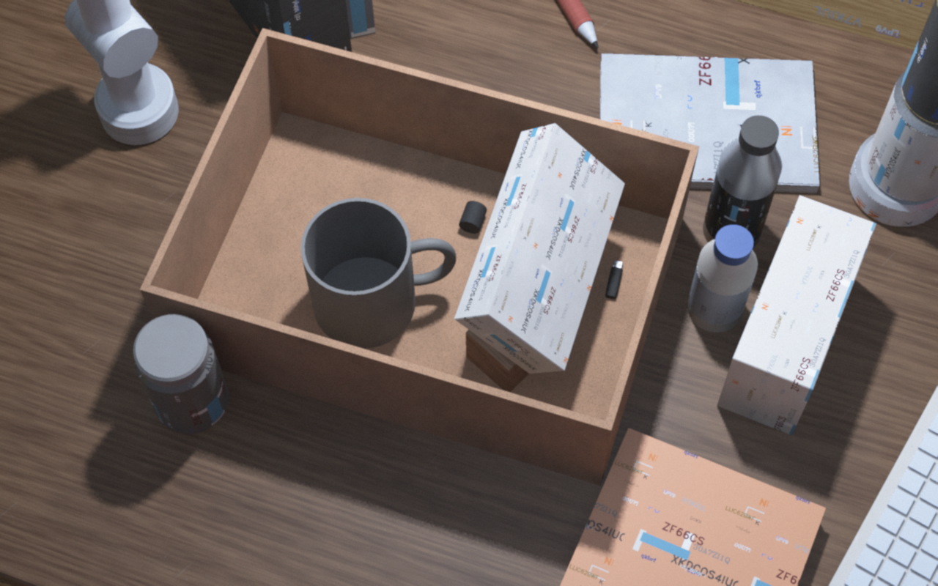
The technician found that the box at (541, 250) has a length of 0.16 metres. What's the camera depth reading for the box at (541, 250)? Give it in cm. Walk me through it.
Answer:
True size: about 16.0 cm (from the question)
Edges: (505, 355), (580, 145)
Size in the image = sqrt((580 - 505)^2 + (355 - 145)^2) = 223 px
Focal length: about 1610 px
Distance = focal length * true size / size in the image = 1610 * 16.0 / 223 = 115.5 cm
